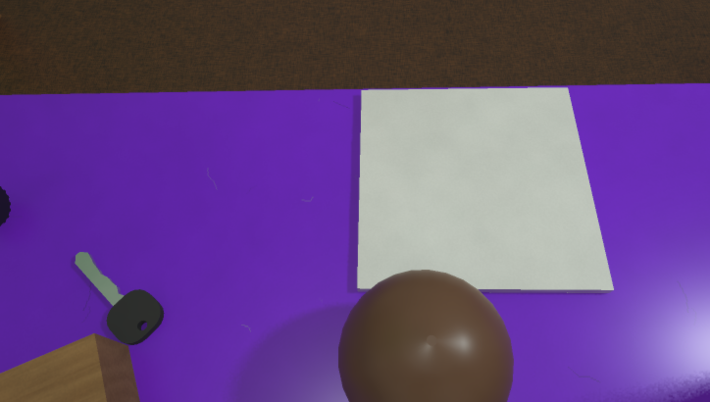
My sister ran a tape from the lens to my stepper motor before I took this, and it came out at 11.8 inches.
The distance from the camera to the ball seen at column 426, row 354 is 5.2 inches.
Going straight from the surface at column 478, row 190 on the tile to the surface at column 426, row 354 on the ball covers 3.9 inches.
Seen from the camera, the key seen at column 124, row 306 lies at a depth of 7.8 inches.
